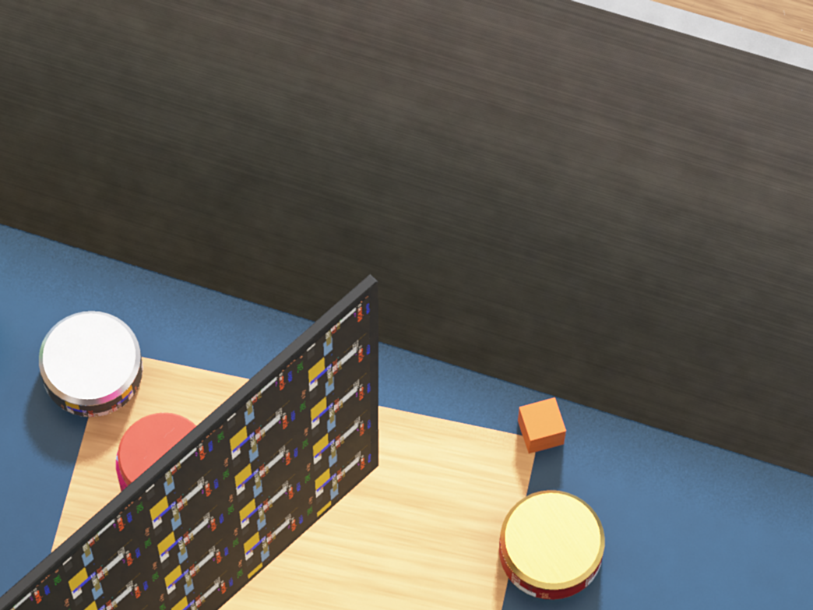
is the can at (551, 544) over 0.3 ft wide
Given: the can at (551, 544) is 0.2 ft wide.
no
